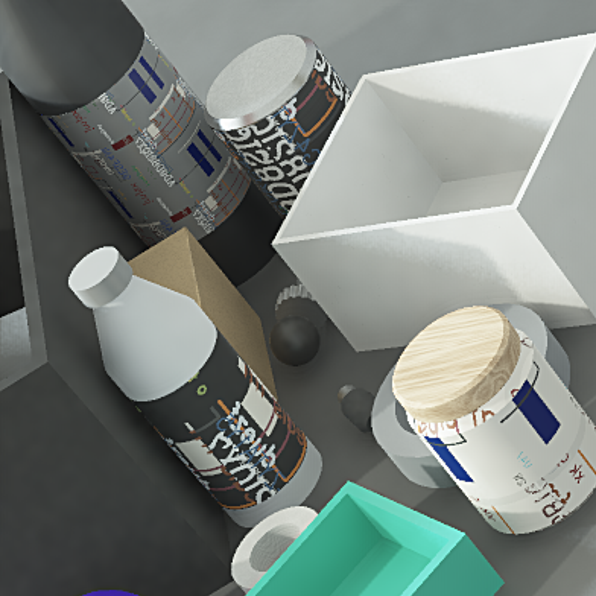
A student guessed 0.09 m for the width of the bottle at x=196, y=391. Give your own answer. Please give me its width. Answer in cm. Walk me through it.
Distance ≈ 177.8 cm
Endpoints: (146, 419), (232, 347)
Apparent span = √((232 − 146)² + (419 − 347)²) = 112 px
Focal length ≈ 3480 px
Actual span = distance × apparent span ÷ focal length = 177.8 × 112 ÷ 3480 = 5.7 cm
